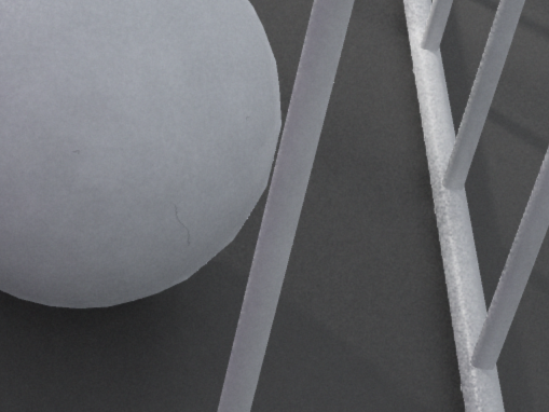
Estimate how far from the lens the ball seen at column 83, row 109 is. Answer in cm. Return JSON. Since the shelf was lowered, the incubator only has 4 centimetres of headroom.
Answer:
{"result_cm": 21.8}
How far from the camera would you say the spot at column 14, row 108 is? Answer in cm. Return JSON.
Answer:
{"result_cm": 21.9}
